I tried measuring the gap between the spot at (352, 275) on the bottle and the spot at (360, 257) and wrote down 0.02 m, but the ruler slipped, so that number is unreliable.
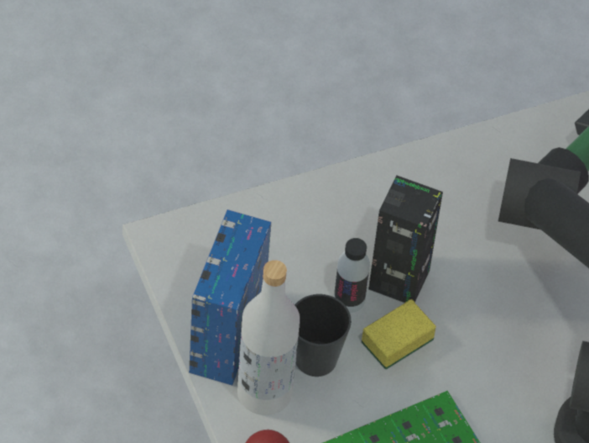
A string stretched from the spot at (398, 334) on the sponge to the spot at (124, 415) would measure 0.79 m.
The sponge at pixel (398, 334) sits 3.79 m from the camera.
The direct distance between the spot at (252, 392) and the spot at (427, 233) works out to 0.32 m.
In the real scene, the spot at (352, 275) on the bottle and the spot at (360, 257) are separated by 0.03 m, point to point.
